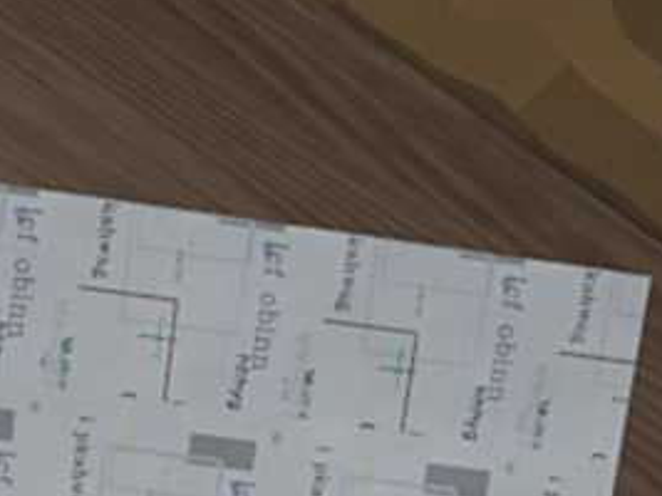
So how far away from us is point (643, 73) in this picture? 0.329m
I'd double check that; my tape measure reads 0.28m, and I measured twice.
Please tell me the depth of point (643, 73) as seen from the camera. 0.28m
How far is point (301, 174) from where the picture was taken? 0.269m
